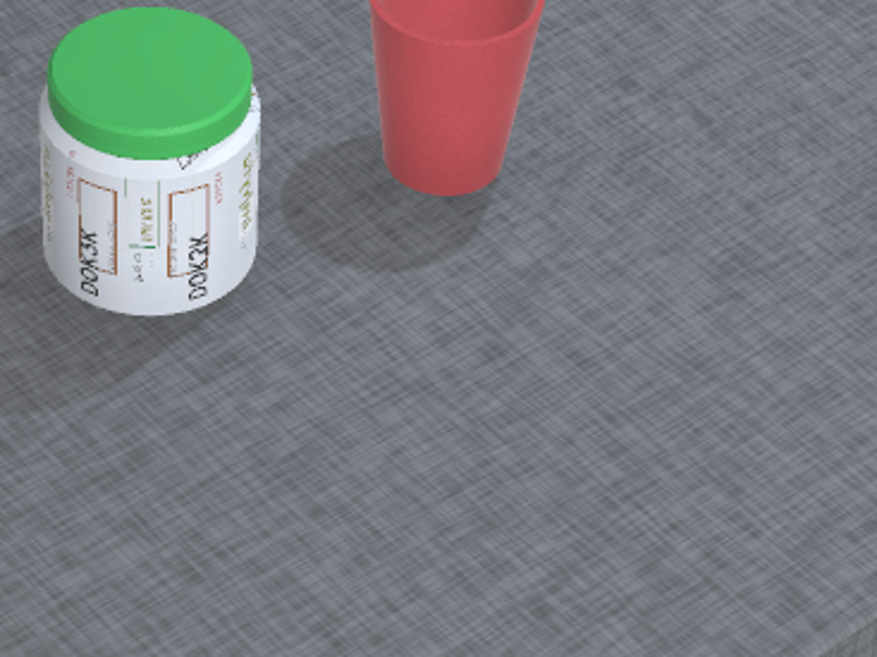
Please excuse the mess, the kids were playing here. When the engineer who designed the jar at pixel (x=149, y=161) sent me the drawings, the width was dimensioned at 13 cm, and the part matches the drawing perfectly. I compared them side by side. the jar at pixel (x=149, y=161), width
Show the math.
Physical span ≈ 13.0 cm (given)
No estimate is needed, so the answer is 13.0 cm.
